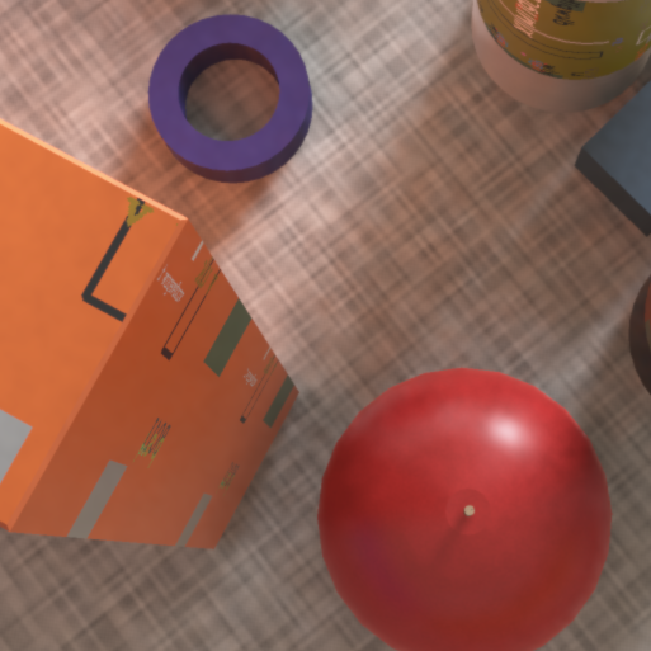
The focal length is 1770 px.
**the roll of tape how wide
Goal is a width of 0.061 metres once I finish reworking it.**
0.05 metres

